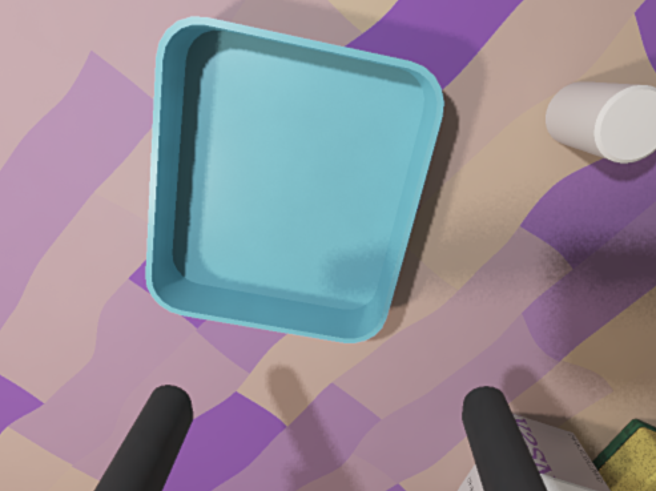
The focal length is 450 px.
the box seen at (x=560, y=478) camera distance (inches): 8.9
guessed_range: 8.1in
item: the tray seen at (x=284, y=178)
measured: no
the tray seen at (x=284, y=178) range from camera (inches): 8.3
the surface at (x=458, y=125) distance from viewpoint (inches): 8
